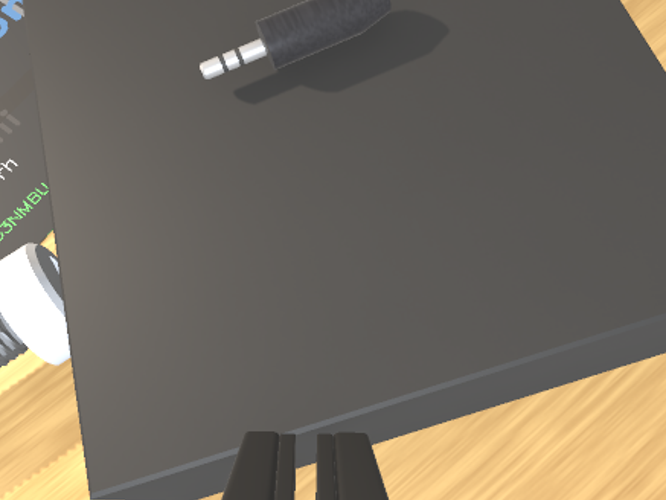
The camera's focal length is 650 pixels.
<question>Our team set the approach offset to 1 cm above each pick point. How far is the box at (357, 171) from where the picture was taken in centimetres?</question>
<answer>Looks like 12.5 cm.</answer>
